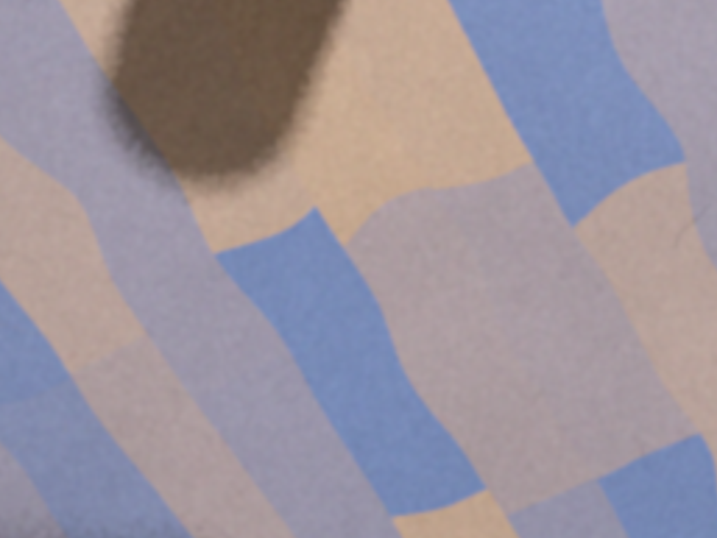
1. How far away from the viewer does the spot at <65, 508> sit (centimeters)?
28.5 cm
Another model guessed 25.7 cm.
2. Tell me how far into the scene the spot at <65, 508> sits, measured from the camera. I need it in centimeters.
28.5 cm
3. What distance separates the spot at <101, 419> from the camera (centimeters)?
27.5 cm
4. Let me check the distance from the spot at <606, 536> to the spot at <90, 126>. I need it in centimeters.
14.8 cm
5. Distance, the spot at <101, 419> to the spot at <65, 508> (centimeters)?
2.7 cm
